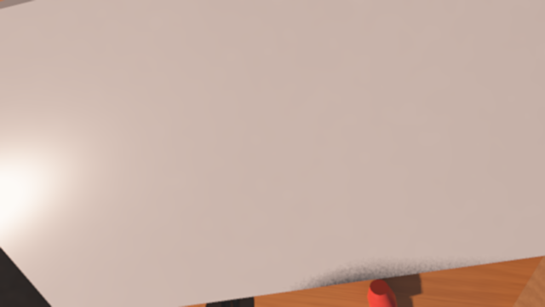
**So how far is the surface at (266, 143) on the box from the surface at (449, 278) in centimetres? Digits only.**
13.3

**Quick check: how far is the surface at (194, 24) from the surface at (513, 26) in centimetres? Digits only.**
3.2

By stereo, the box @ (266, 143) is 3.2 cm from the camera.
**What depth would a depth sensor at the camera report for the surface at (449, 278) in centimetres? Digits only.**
12.1

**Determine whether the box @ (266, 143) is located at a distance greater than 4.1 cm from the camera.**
no

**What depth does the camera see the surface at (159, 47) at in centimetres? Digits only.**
2.7

